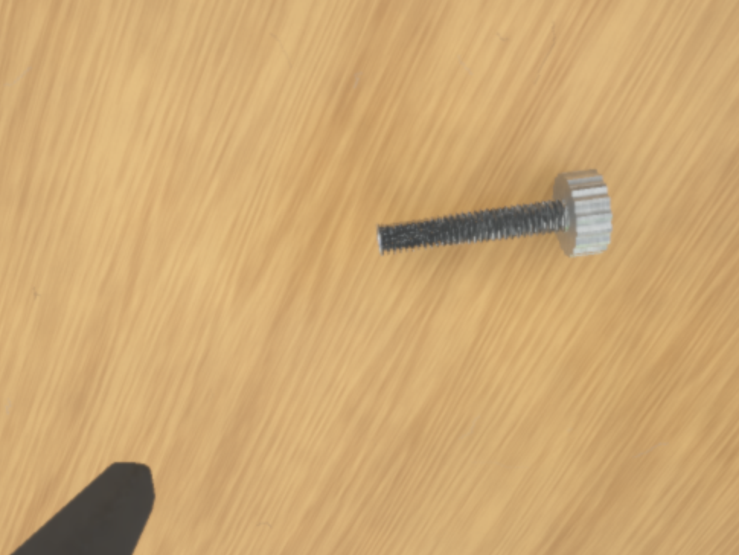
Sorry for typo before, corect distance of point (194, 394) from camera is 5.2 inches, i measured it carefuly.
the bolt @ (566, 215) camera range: 4.2 inches.
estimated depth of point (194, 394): 5.2 inches.
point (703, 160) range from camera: 4.4 inches.
